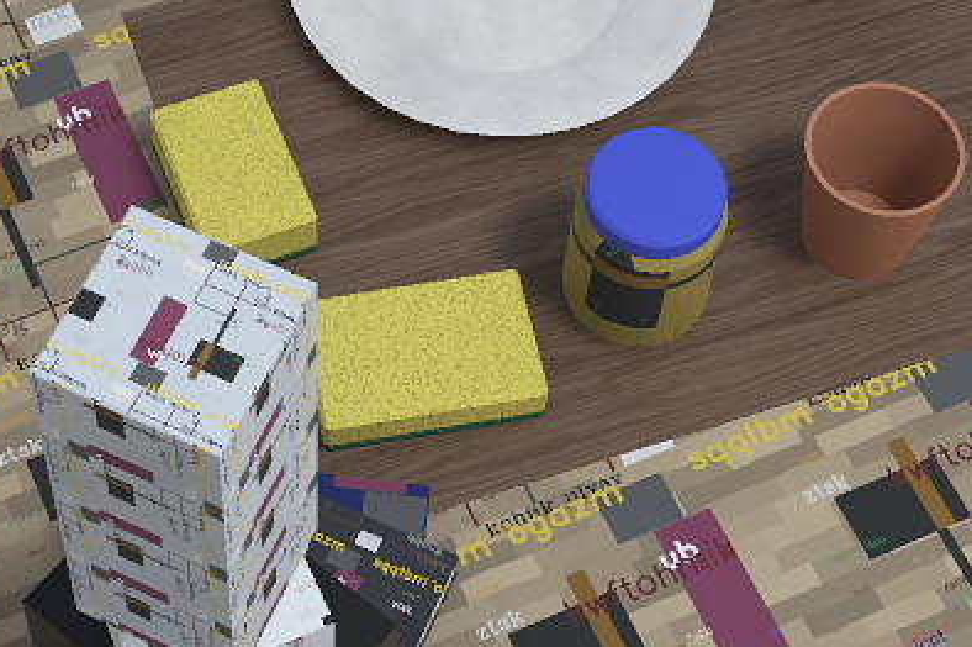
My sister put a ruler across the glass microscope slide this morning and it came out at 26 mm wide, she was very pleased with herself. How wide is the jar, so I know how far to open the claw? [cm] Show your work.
Distance from the camera ≈ 120.1 cm
Opposite edges: (572, 217), (715, 255)
Size in the image = sqrt((715 - 572)^2 + (255 - 217)^2) = 148 px
Focal length ≈ 2500 px
Real size = distance from the camera * size in the image / focal length = 120.1 * 148 / 2500 = 7.1 cm
